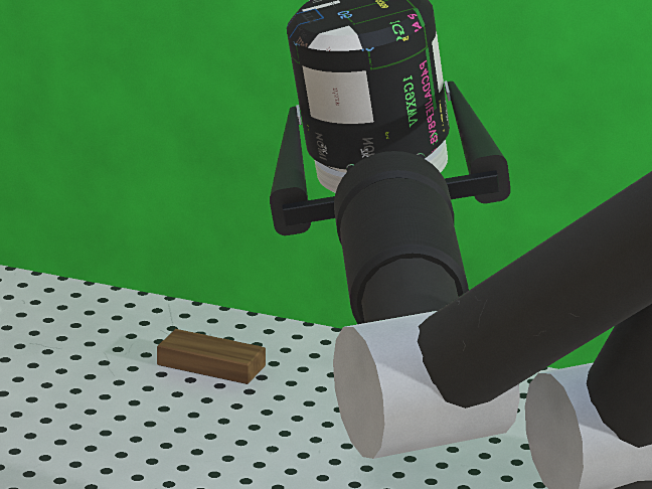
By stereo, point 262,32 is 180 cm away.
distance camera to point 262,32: 180 cm.
